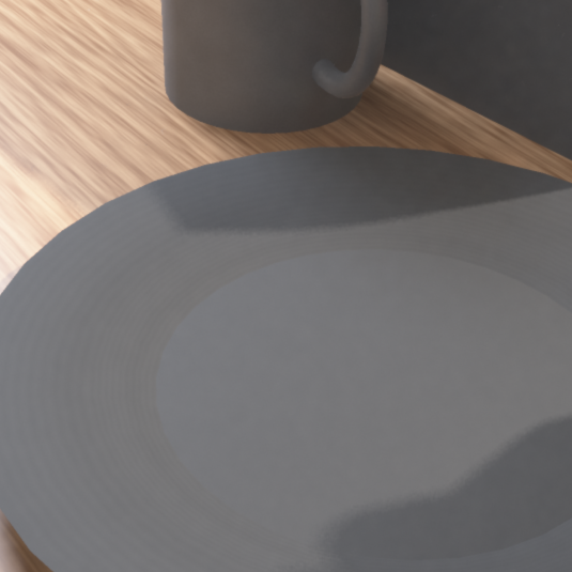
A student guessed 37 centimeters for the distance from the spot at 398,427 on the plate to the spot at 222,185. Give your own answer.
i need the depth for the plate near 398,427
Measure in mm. It's 362 mm away.
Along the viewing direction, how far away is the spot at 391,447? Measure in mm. About 354 mm.
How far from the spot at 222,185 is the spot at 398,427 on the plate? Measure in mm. About 132 mm, straight-line.
